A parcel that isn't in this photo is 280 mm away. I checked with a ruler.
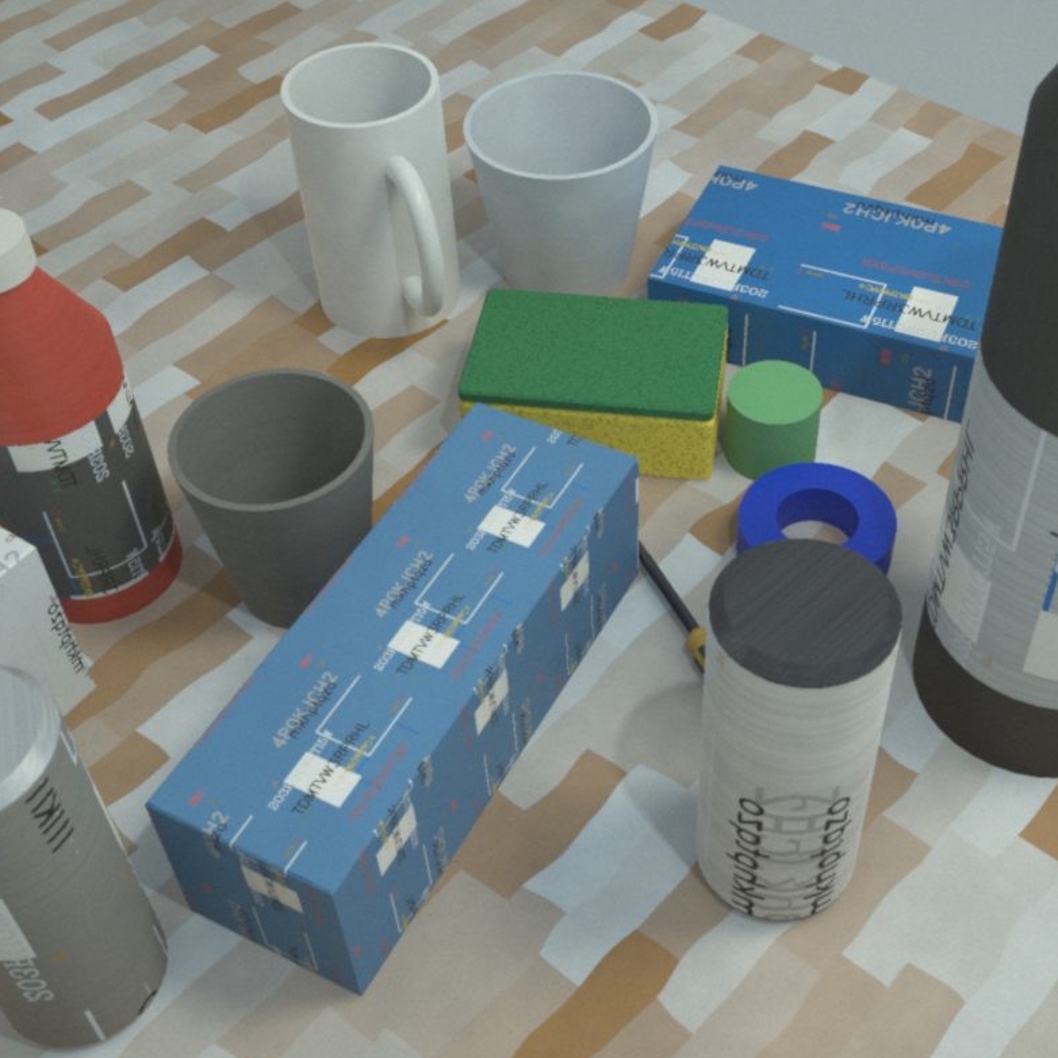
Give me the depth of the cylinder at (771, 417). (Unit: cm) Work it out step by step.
Real span ≈ 3.7 cm
Edges: (727, 418), (819, 423)
Span in the image = √((819 − 727)² + (423 − 418)²) = 92 px
Focal length ≈ 1540 px
Distance from the camera = focal length × real span ÷ span in the image = 1540 × 3.7 ÷ 92 = 61.9 cm
